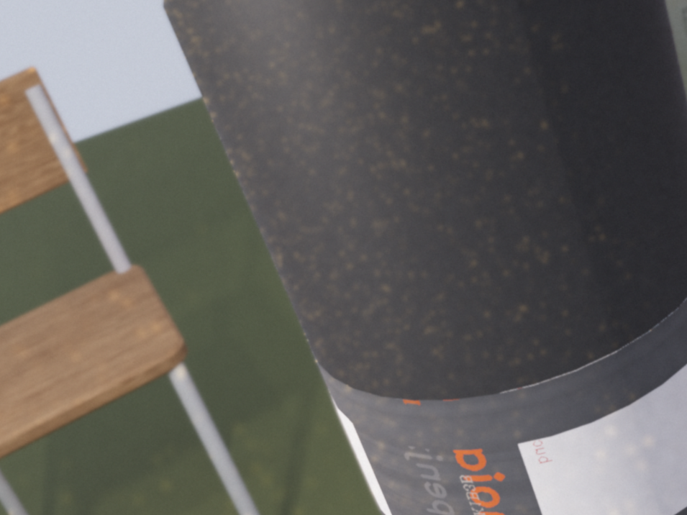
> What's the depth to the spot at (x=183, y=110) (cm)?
Estimated at 451.9 centimeters.
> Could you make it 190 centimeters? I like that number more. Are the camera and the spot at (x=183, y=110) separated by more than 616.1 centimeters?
no
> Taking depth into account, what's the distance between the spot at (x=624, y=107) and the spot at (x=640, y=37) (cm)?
1.2 centimeters
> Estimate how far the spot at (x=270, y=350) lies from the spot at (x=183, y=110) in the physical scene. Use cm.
My estimate is 229.1 centimeters.
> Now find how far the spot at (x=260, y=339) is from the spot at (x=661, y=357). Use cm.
It's about 233.4 centimeters.
